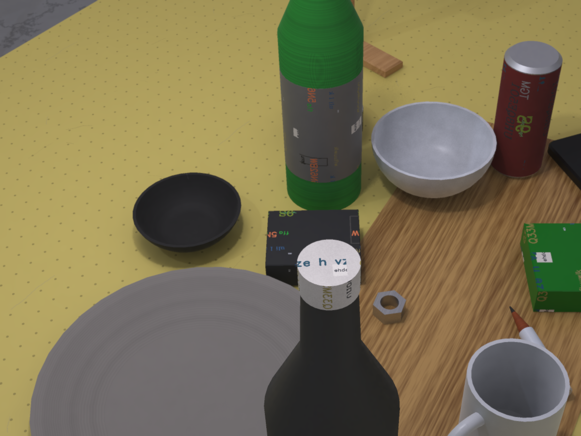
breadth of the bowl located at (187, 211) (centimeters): 10.3
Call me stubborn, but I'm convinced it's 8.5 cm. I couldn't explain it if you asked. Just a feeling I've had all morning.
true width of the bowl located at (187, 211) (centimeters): 10.3
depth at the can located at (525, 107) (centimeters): 83
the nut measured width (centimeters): 2.8
